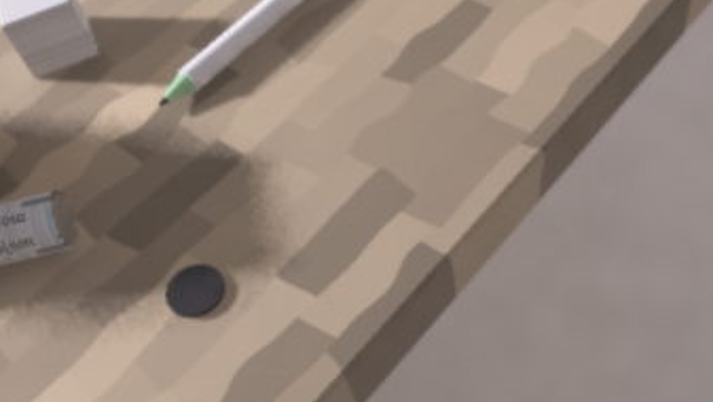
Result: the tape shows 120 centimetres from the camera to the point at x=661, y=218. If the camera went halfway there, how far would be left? 60 centimetres
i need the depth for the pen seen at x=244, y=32 41.1 centimetres
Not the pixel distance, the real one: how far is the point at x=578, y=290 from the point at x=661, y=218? 17.8 centimetres
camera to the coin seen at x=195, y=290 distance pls 33.1 centimetres
